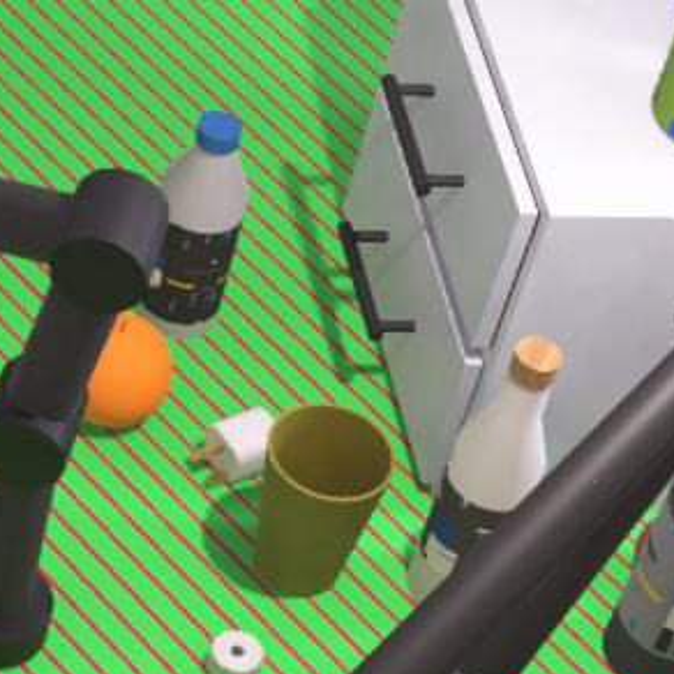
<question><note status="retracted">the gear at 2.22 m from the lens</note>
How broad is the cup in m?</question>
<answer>About 0.07 m.</answer>
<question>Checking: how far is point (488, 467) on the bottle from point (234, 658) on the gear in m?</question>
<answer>About 0.2 m.</answer>
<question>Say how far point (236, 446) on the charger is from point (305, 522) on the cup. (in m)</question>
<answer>About 0.12 m.</answer>
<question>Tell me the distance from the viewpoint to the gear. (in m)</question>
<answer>About 1.8 m.</answer>
